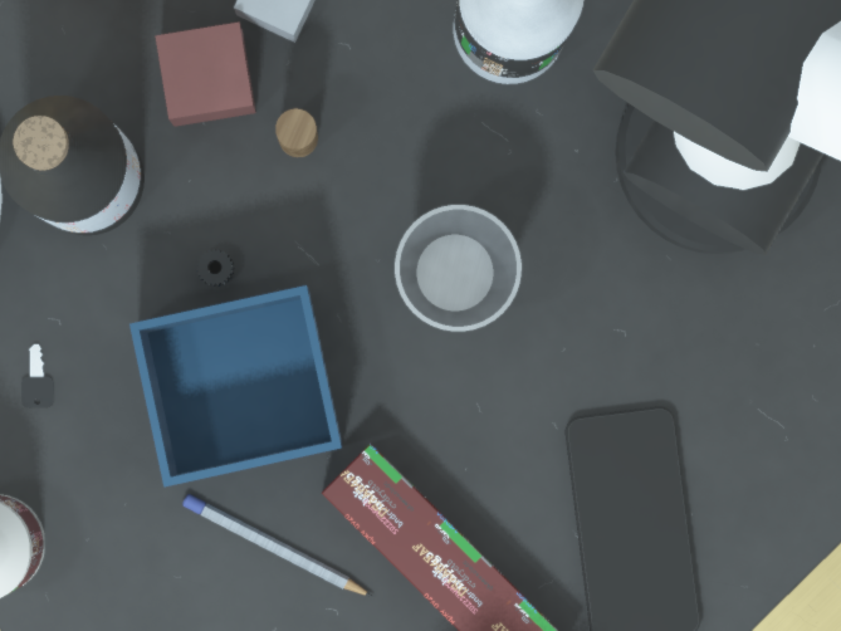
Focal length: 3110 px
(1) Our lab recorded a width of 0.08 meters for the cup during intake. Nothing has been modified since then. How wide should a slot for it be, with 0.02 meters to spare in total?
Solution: 0.1 meters
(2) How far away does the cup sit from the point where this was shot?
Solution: 2.03 meters
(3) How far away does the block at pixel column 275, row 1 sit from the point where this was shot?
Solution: 2 meters
